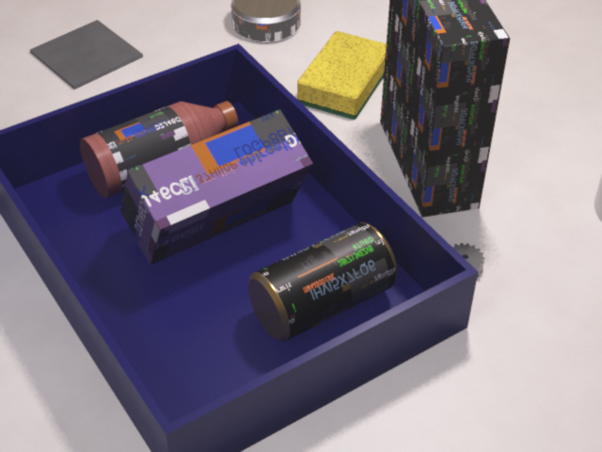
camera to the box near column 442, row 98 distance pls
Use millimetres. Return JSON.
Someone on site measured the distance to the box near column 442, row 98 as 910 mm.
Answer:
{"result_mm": 910}
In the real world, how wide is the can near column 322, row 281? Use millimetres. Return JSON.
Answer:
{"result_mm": 63}
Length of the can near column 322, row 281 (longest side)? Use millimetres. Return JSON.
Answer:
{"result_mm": 132}
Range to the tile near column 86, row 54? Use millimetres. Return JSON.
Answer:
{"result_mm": 1200}
